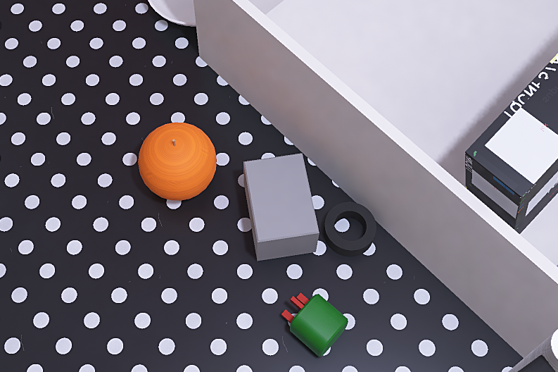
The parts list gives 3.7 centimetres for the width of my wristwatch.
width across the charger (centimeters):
6
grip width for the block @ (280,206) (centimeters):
6
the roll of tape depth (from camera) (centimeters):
86
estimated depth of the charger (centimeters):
78
